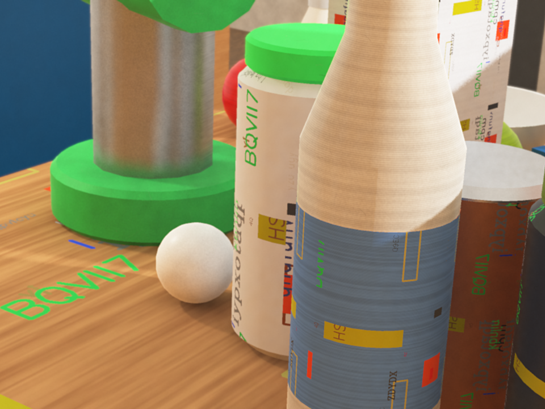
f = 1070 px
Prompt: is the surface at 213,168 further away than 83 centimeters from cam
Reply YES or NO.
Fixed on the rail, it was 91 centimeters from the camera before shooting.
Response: YES

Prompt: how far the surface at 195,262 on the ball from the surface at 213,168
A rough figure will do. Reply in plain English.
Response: It comes to 19 centimeters.

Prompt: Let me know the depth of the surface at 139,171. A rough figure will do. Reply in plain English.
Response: Depth: 88 centimeters.

